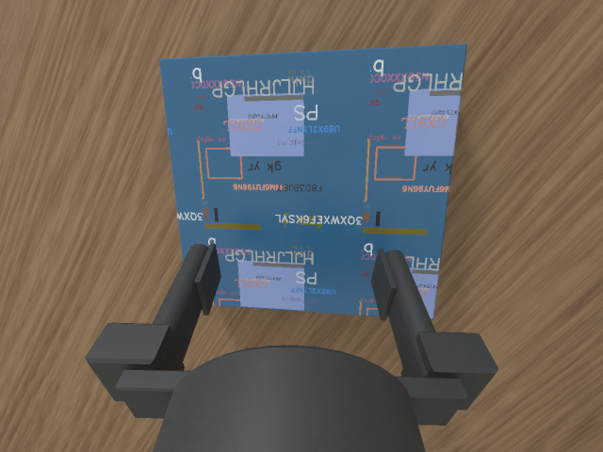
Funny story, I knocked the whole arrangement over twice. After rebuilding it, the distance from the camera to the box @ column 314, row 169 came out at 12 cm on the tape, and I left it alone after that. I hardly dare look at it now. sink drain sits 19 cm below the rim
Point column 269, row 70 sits 11.3 cm from the camera.
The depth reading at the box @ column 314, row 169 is 12 cm.
